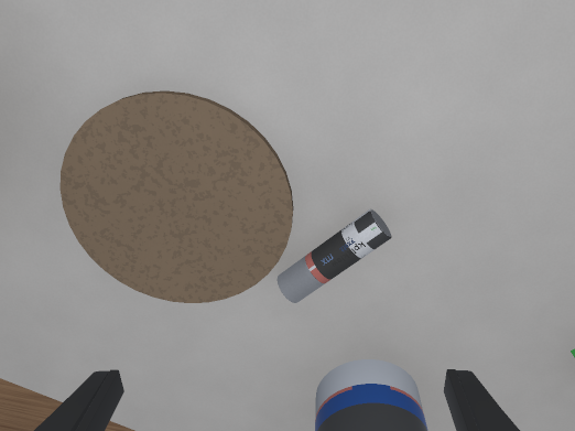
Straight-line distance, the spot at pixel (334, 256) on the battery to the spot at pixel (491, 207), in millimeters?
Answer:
roughly 67 millimetres
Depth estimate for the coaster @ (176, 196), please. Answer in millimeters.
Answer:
roughly 177 millimetres
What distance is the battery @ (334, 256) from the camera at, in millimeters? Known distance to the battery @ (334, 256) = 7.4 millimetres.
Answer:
I think there's been a mix-up: it looks like 173 millimetres, not 7.4 millimetres.
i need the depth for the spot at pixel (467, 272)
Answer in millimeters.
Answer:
roughly 187 millimetres
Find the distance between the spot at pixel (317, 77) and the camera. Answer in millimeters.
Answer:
roughly 156 millimetres
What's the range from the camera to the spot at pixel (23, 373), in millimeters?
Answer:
roughly 234 millimetres
